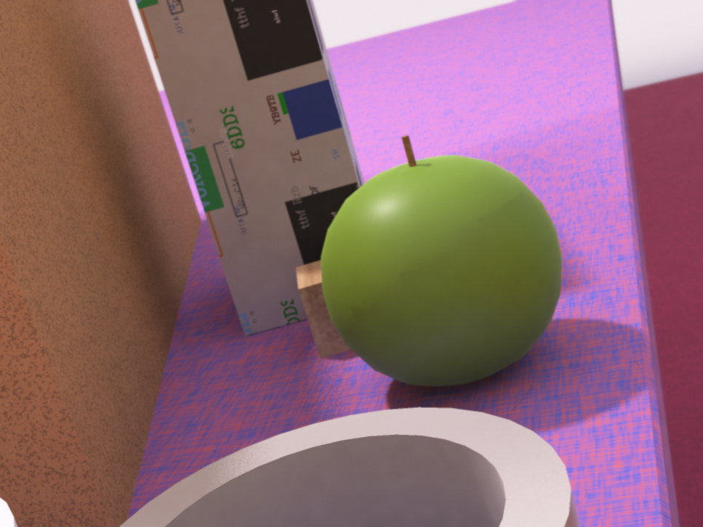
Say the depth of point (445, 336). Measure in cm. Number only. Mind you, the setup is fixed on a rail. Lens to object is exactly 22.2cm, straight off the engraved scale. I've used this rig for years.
22.2

